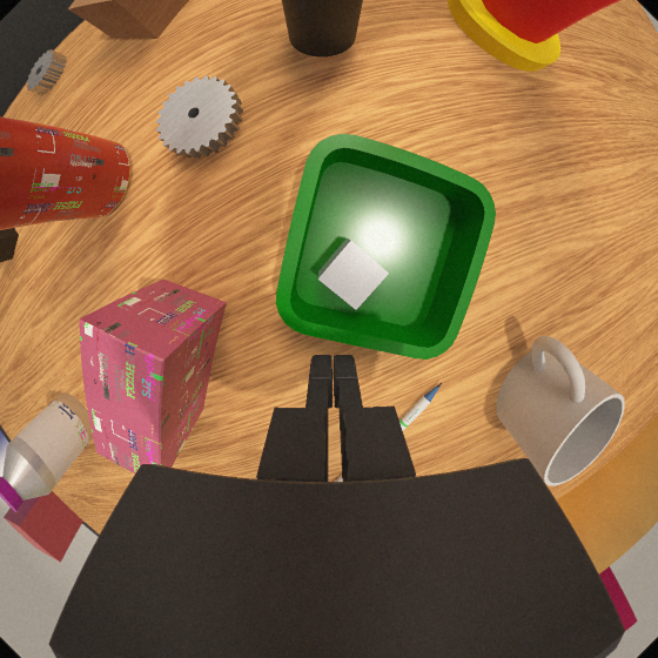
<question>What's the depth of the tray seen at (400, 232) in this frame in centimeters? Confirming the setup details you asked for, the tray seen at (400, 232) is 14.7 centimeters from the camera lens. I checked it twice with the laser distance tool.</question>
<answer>14.7</answer>
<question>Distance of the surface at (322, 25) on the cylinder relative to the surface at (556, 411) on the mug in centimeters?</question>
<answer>25.3</answer>
